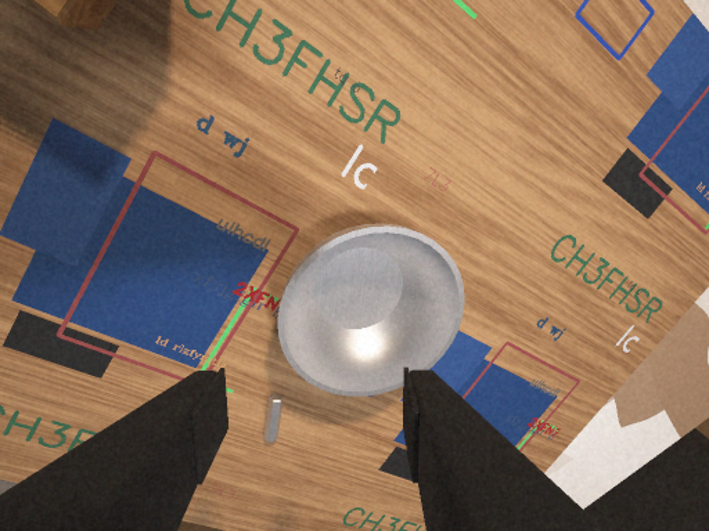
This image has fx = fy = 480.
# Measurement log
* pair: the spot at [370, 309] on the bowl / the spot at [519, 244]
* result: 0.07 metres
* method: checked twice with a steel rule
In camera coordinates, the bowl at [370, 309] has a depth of 0.2 metres.
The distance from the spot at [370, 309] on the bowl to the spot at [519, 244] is 0.07 metres.
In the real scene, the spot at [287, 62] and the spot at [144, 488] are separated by 0.14 metres, point to point.
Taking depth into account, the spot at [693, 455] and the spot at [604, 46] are 1.03 metres apart.
